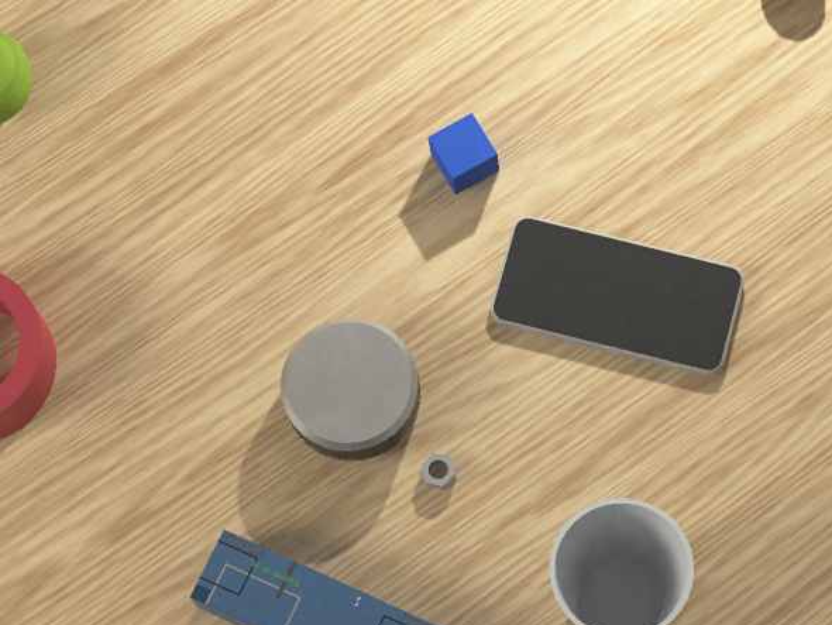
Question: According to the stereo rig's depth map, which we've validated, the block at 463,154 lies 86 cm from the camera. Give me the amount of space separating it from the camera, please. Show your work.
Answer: Distance ≈ 86.0 cm (given)
There's nothing to calculate: the depth is 86.0 cm.
